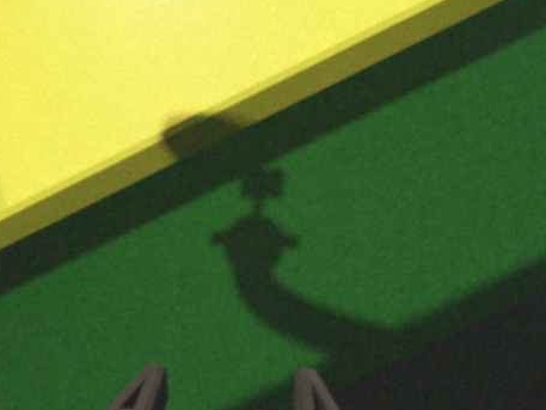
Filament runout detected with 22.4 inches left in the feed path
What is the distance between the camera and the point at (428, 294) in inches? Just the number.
29.3
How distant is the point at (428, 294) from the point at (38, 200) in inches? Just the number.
28.9
